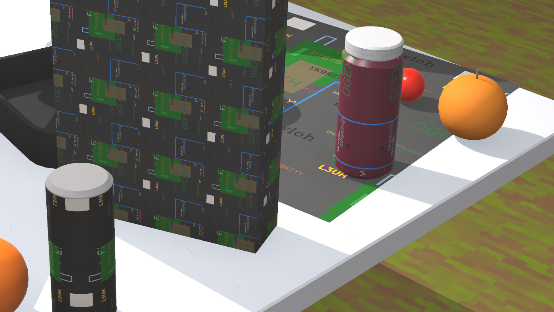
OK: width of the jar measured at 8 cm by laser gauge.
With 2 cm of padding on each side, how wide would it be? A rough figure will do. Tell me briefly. Going by the figure you gave, it's 12 cm.
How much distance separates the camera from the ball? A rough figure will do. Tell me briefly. The camera is 181 cm from the ball.
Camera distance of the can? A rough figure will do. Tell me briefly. 125 cm from the camera.
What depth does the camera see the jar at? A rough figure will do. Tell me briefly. The depth is 157 cm.
